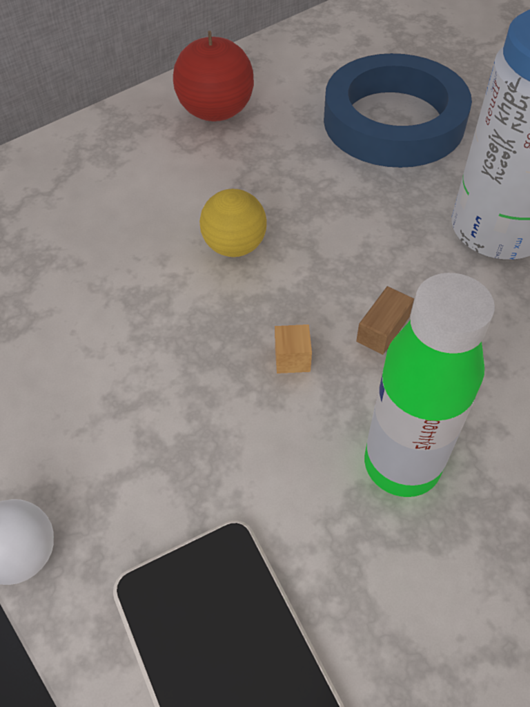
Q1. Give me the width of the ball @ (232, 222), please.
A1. roughly 4.2 cm

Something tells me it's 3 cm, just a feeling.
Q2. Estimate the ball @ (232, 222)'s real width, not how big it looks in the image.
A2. roughly 4.2 cm

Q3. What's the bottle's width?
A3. roughly 4 cm

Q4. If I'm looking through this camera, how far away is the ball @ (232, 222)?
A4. roughly 43.4 cm

